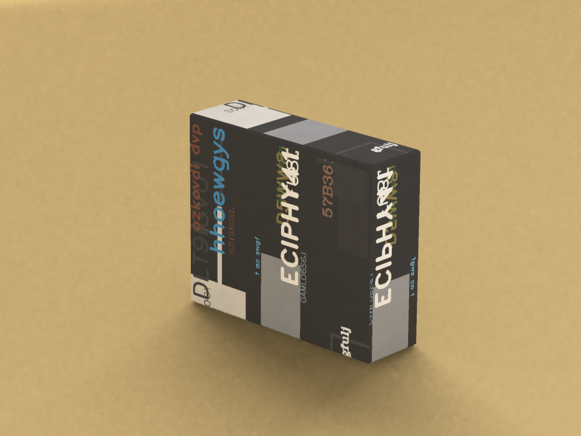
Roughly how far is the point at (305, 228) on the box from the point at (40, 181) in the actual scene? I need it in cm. ~22.3 centimetres
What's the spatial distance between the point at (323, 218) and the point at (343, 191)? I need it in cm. ~1.6 centimetres
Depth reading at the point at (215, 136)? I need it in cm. ~94.9 centimetres
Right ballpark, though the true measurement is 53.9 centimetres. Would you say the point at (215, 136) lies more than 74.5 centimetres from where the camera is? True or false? false
